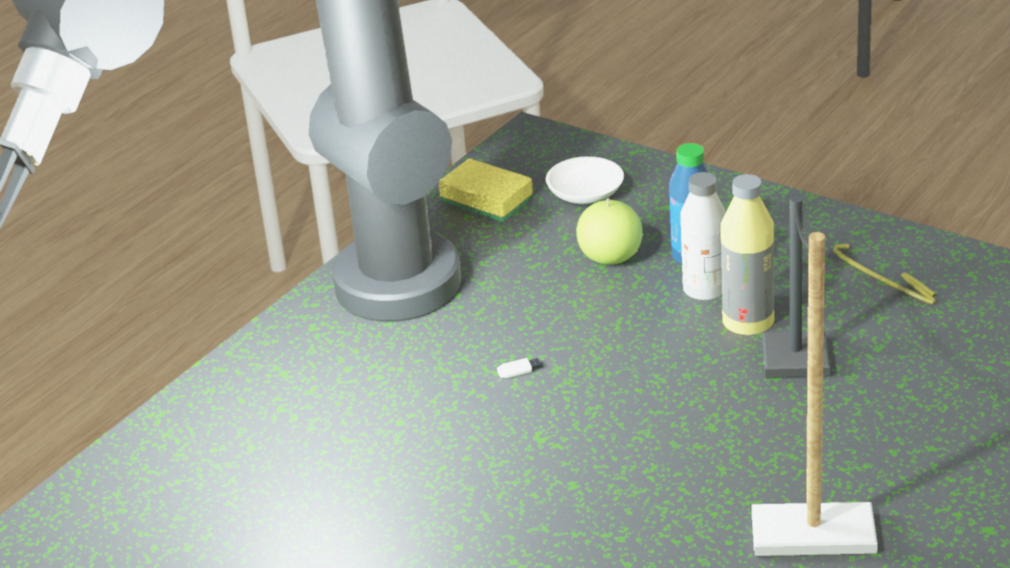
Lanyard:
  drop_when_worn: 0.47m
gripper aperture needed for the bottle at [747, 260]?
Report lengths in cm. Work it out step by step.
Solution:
Depth: about 204.1 cm
Edge pixels: (721, 254), (773, 254)
Size in the image = 773 - 721 = 52 px
Focal length: about 1920 px
True size = depth * size in the image / focal length = 204.1 * 52 / 1920 = 5.5 cm
